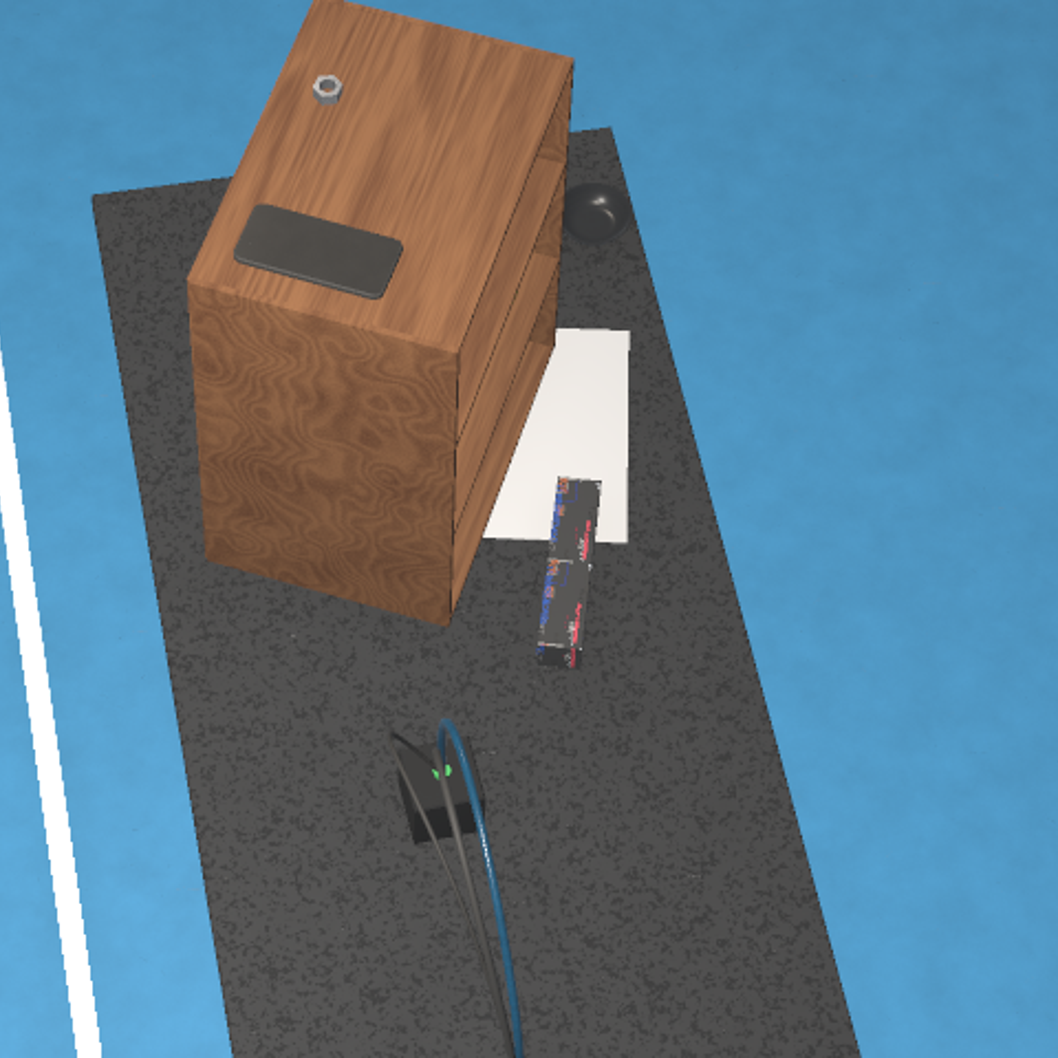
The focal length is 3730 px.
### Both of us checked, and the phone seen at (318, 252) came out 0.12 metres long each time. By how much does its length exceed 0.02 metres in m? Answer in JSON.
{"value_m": 0.1}

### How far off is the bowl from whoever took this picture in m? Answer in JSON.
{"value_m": 3.36}

